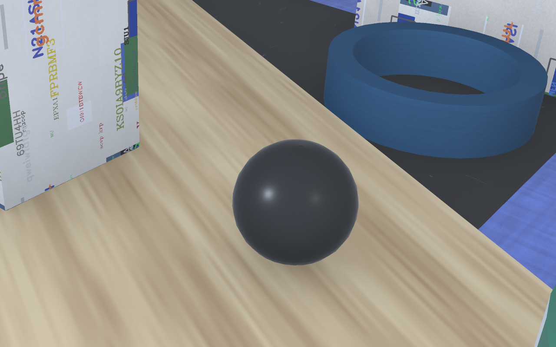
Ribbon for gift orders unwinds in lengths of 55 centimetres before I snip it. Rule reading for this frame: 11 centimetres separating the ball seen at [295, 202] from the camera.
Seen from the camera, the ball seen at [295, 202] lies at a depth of 11 centimetres.
